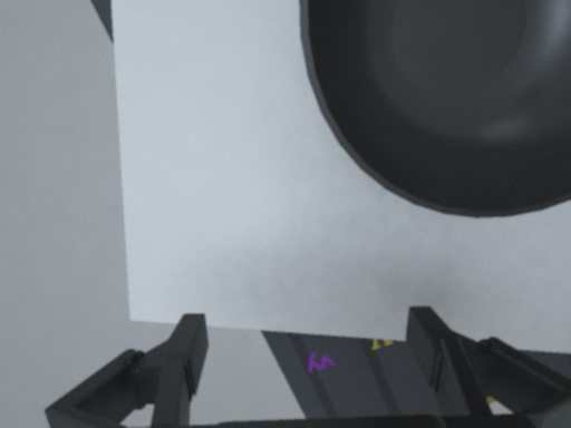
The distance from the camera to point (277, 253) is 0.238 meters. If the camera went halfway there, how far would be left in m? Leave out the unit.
0.119
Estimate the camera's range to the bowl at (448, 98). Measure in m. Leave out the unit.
0.201
